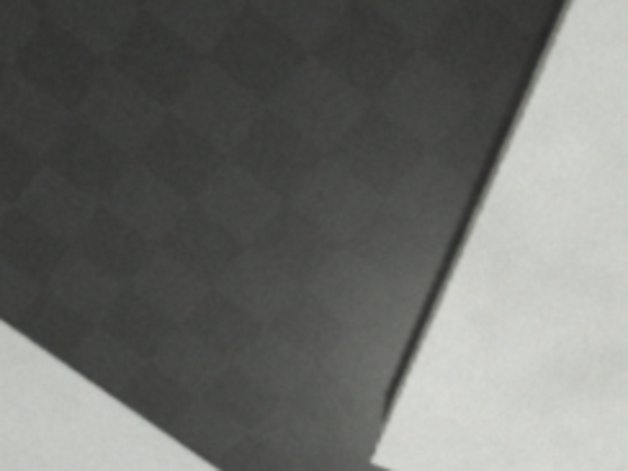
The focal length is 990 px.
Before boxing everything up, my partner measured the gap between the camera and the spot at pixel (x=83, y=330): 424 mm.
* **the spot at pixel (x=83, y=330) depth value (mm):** 424
